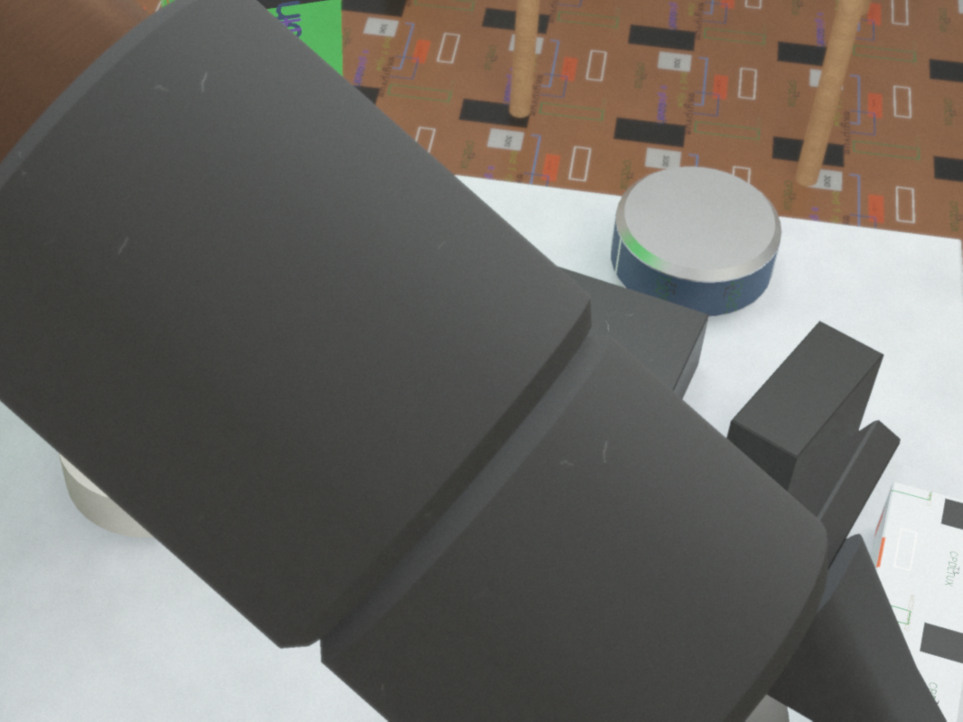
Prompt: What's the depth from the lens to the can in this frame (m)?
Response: It's roughly 0.84 m from the lens.

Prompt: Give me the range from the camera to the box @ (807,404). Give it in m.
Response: 0.738 m, roughly.

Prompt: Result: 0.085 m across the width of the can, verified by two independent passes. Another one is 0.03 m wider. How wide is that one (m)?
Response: Going by the figure you gave, it's 0.115 m.

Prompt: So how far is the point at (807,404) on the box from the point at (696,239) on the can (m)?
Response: It comes to 0.135 m.

